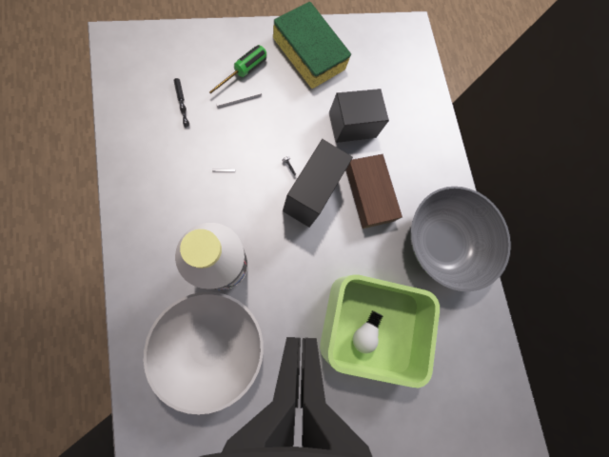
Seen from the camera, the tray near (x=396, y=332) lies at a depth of 16in.
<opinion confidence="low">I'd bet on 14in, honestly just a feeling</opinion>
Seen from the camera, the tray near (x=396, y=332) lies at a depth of 16in.
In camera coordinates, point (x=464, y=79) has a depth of 52in.
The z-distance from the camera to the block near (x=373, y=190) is 17in.
